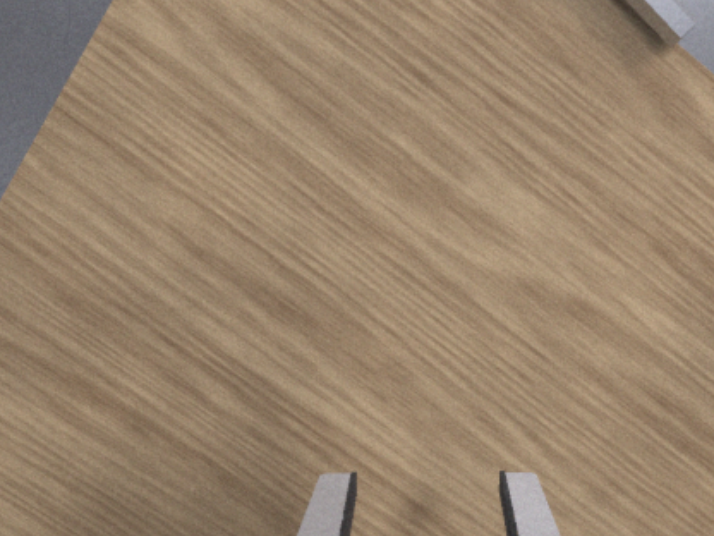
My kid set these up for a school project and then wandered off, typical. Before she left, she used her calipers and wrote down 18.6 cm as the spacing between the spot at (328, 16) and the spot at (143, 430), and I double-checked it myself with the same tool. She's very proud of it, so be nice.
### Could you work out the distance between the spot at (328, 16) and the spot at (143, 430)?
18.6 cm

